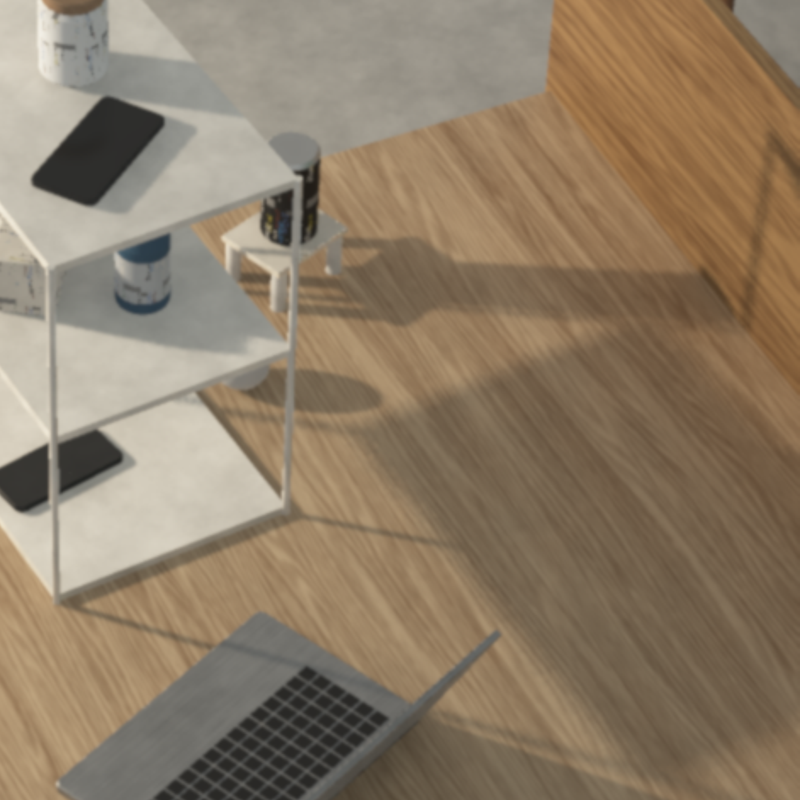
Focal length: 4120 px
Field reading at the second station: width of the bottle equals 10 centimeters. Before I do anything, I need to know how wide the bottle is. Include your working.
Actual size = 10.0 cm, as given
There's nothing to calculate: the width is 10.0 cm.
